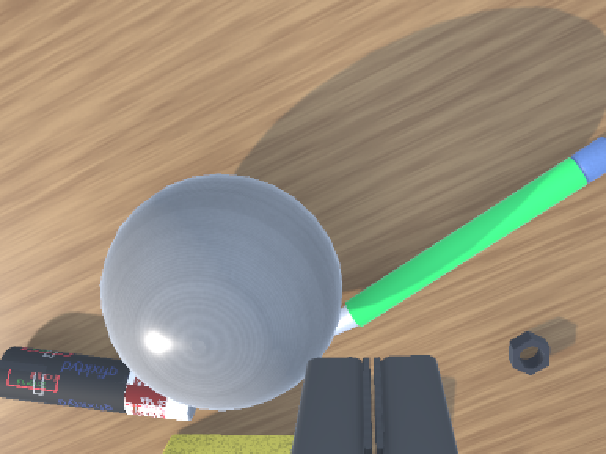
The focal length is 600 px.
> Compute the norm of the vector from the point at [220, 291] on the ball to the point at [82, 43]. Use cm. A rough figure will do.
~10 cm
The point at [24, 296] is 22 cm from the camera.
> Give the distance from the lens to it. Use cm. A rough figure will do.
22 cm
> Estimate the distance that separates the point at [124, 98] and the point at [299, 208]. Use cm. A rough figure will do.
~7 cm
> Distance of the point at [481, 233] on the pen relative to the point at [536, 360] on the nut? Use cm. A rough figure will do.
~6 cm
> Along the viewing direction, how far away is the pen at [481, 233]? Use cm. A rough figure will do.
~19 cm
